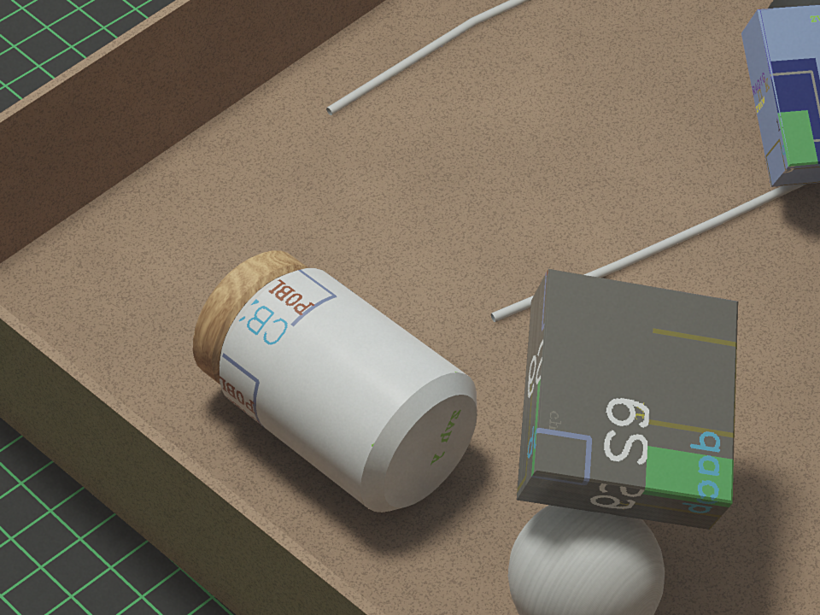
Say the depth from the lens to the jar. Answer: 869 mm.
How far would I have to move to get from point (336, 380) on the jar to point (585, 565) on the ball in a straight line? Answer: 121 mm.
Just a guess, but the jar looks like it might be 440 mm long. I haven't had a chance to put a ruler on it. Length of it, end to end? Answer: 115 mm.
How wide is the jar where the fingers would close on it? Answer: 61 mm.
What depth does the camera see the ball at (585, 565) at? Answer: 822 mm.
